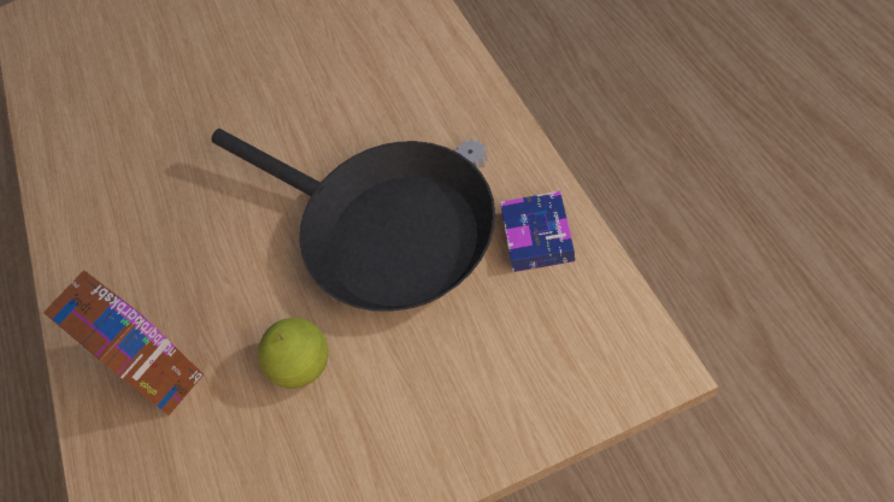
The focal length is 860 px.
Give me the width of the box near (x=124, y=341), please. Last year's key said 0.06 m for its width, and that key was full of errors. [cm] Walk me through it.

Depth ≈ 89.1 cm
Opposite edges: (106, 364), (145, 318)
Apparent size = sqrt((145 - 106)^2 + (364 - 318)^2) = 60 px
True size = depth * apparent size / focal length = 89.1 * 60 / 860 = 6.2 cm
